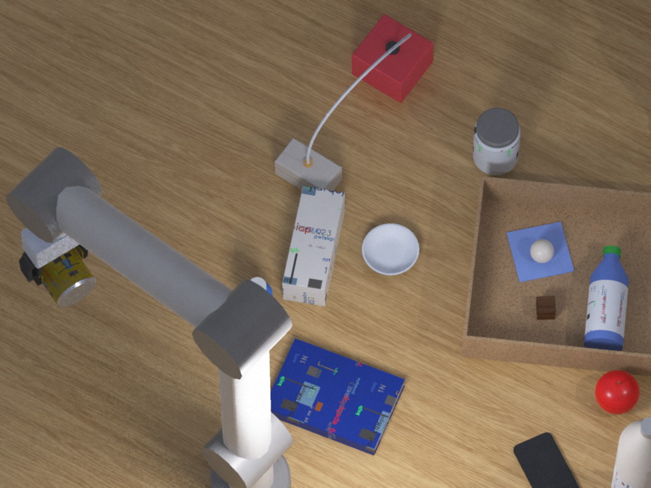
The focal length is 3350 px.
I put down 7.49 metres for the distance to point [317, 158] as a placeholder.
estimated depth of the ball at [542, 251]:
5.59 metres.
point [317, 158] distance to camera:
5.66 metres.
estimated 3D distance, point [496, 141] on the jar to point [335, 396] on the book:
0.51 metres.
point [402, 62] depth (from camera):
5.72 metres.
